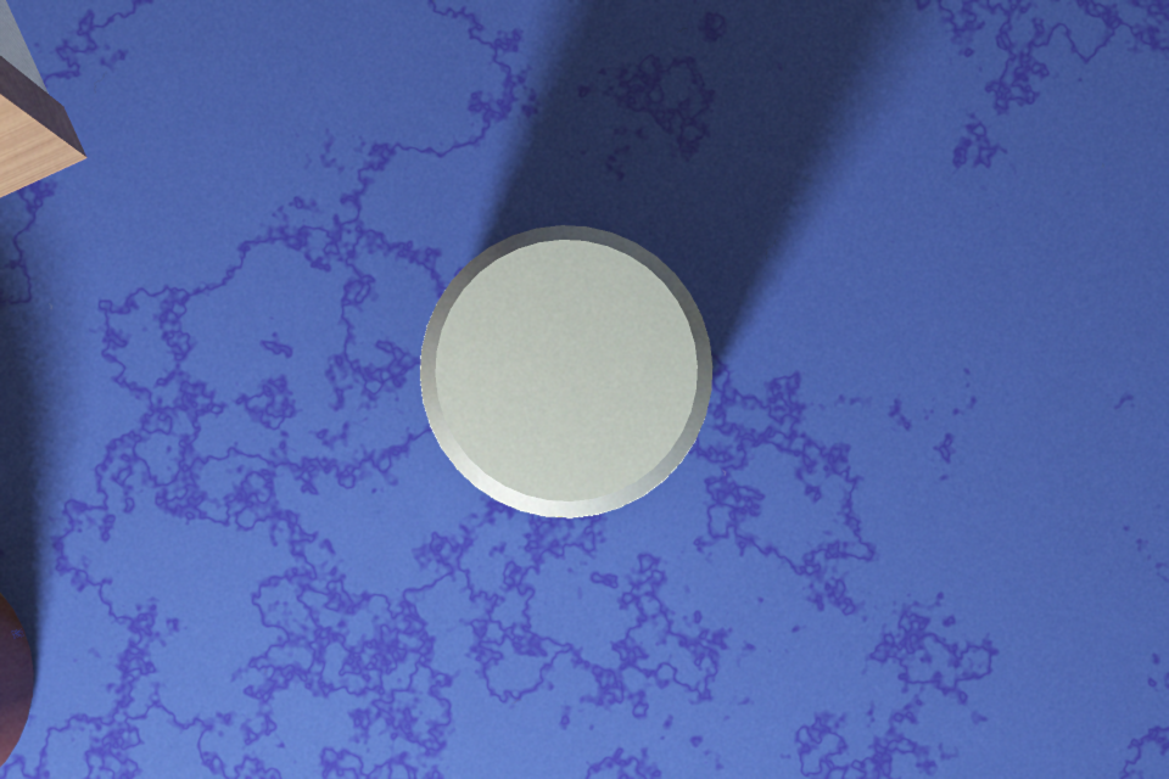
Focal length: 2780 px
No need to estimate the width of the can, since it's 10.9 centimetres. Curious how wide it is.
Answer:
10.9 centimetres
